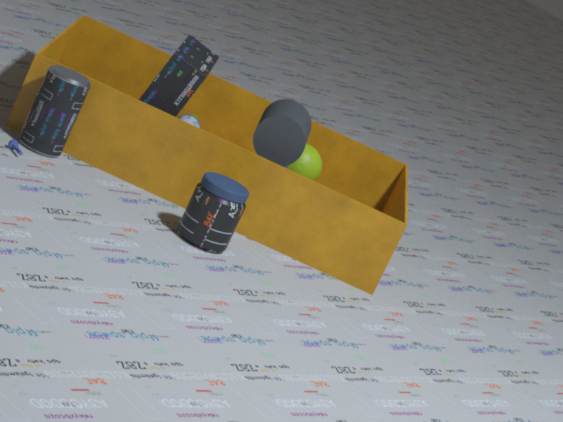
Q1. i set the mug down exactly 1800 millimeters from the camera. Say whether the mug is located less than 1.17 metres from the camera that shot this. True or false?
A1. False

